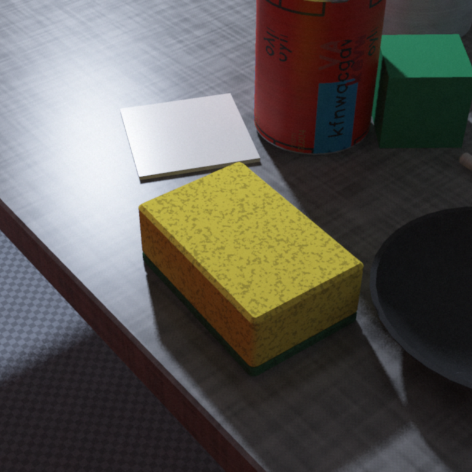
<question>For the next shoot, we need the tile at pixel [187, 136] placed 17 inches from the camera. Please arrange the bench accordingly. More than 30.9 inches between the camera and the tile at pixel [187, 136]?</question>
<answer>No</answer>
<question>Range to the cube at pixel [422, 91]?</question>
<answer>20.6 inches</answer>
